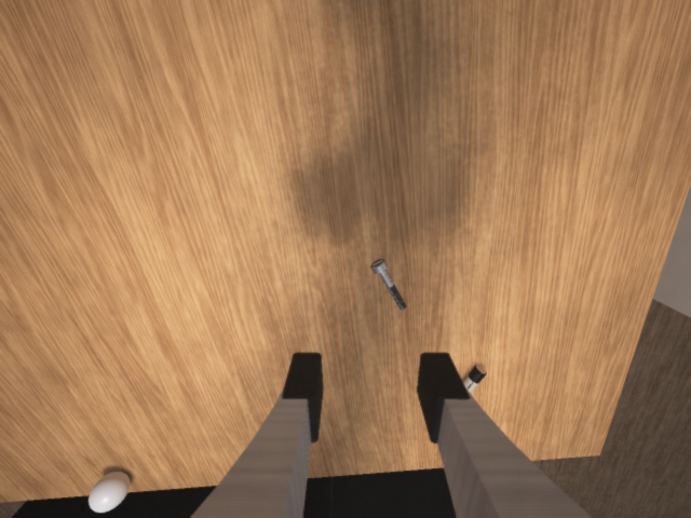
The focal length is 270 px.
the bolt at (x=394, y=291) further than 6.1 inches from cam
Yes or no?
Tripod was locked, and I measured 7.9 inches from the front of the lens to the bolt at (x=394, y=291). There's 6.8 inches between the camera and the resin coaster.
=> Yes.
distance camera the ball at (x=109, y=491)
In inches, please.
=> 10.8 inches.
